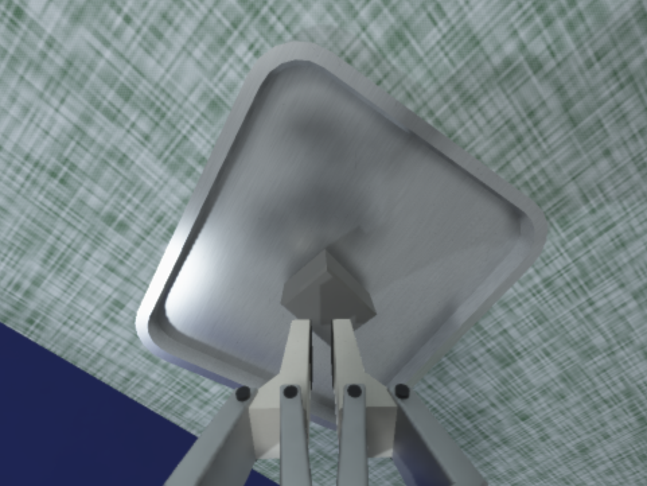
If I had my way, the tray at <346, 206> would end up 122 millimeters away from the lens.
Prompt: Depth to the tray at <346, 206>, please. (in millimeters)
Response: 151 millimeters

